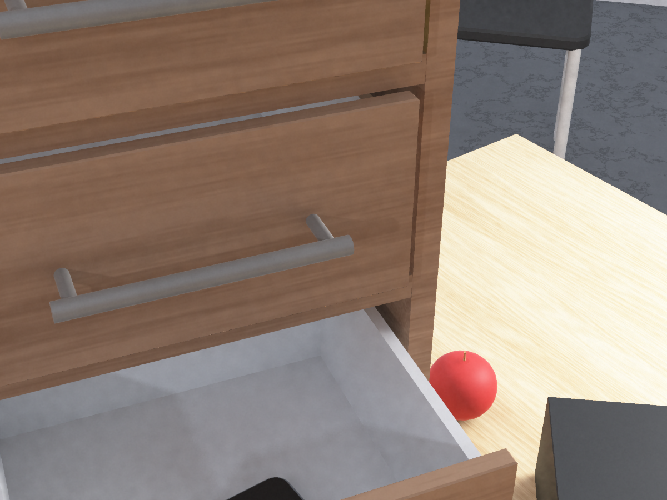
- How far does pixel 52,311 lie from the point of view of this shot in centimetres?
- Roughly 49.8 centimetres.
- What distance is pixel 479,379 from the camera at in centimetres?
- 94.6 centimetres from the camera.
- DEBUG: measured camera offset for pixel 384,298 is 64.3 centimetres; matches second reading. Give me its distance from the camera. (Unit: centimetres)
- The camera is 64.3 centimetres from pixel 384,298.
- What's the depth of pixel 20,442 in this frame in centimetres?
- The camera is 72 centimetres from pixel 20,442.
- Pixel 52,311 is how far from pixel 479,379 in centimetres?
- 53.1 centimetres
